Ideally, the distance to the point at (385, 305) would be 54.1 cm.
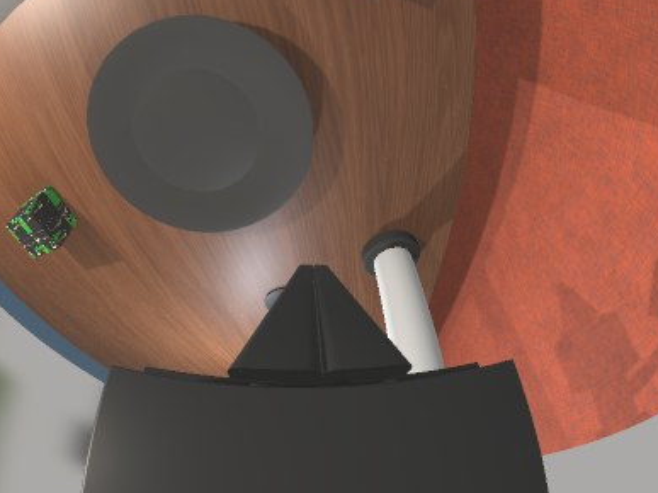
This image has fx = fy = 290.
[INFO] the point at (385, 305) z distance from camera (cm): 36.3
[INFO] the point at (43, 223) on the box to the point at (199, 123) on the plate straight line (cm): 29.4
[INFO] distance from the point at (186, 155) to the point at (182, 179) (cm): 3.5
